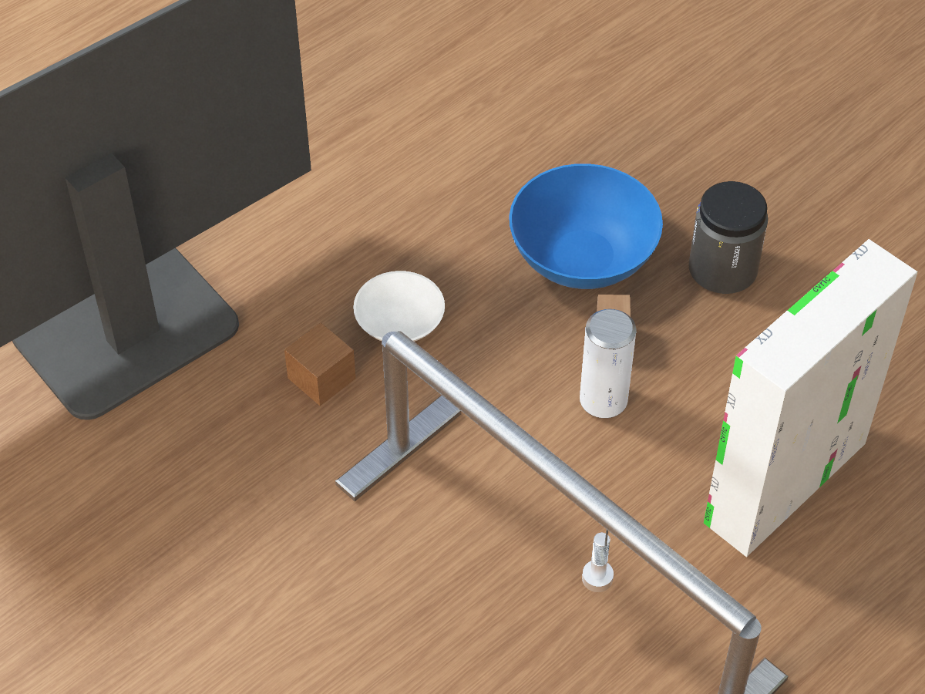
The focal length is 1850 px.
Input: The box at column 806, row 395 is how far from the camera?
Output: 174 cm
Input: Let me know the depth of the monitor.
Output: 195 cm
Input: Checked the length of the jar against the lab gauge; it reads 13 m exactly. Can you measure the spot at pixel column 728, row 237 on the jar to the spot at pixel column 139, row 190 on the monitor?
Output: 65 cm
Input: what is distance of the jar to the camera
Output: 206 cm
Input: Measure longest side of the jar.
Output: Roughly 13 cm. The 13 m figure must have the wrong number or unit.
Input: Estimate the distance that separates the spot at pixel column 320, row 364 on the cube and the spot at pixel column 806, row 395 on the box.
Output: 55 cm
